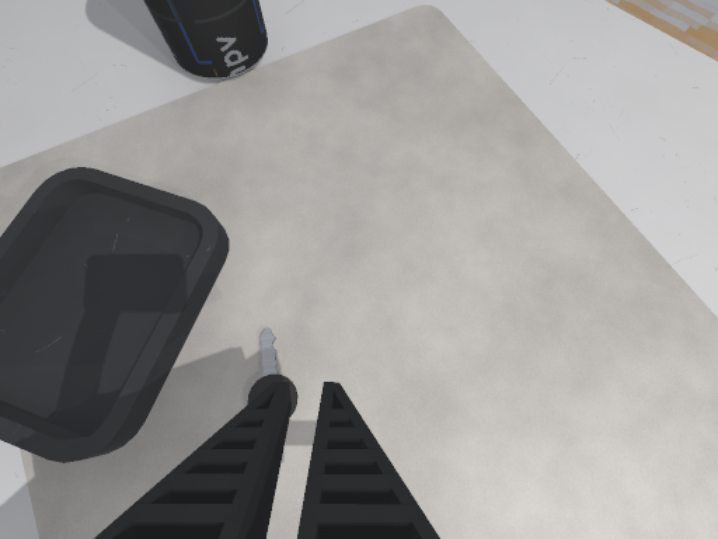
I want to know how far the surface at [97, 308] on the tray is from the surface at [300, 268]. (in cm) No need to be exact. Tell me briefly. ~11 centimeters
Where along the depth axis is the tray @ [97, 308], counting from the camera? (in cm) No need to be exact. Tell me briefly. 18 centimeters, roughly.
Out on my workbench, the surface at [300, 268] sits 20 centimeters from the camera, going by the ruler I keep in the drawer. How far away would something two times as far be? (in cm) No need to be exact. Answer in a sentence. Going by the figure you gave, it's 40 centimeters.
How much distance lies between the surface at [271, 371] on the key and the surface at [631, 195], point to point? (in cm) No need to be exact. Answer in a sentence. It comes to 24 centimeters.
